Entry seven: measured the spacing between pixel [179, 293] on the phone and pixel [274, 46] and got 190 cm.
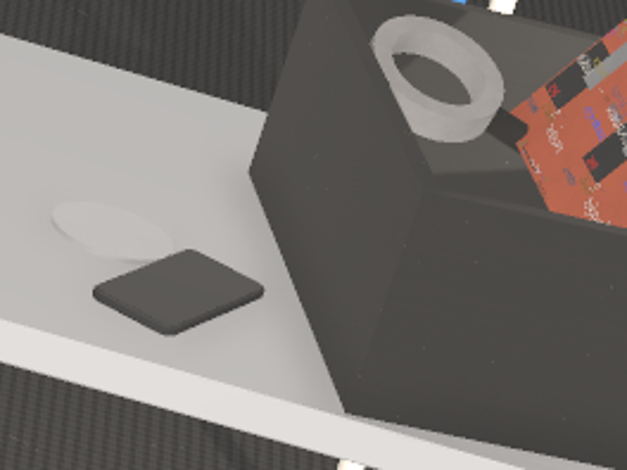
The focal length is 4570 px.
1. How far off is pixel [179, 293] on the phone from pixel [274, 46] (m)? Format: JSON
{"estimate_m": 1.9}
